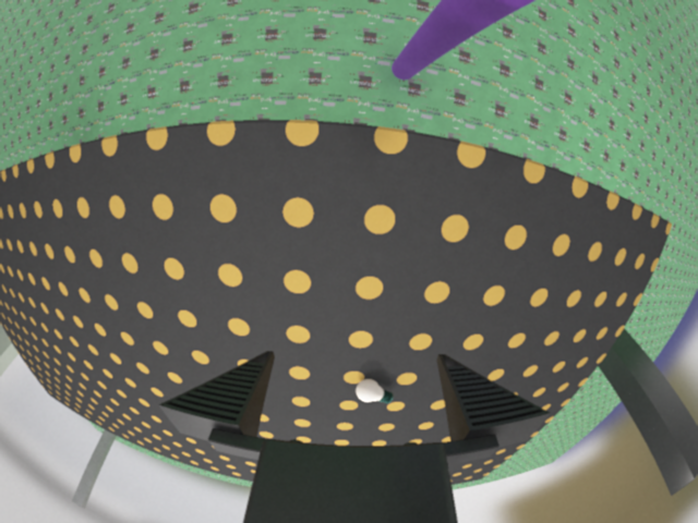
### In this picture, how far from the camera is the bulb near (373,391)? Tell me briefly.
Depth: 255 millimetres.

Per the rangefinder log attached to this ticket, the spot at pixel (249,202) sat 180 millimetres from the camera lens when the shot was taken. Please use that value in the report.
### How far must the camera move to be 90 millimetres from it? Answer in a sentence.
Going by the figure you gave, it's 90 millimetres.

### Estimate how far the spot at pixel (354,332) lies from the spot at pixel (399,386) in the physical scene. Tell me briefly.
Straight line: 97 millimetres.

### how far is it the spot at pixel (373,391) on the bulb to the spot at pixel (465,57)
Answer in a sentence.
It comes to 1108 millimetres.

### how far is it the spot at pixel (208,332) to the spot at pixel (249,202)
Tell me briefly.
Straight line: 144 millimetres.

